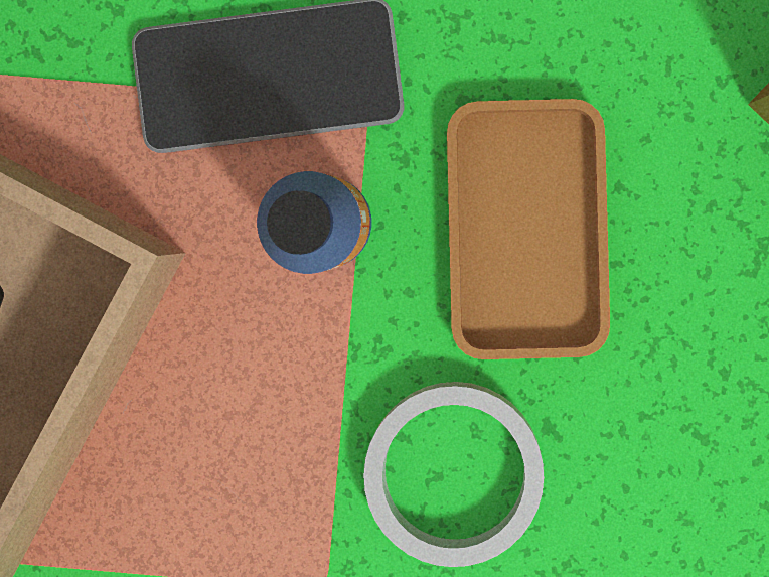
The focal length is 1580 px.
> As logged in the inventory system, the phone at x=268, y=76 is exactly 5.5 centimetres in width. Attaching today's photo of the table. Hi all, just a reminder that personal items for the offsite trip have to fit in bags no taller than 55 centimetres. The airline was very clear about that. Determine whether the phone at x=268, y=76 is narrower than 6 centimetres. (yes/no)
yes
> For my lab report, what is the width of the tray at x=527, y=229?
approx. 6.8 centimetres
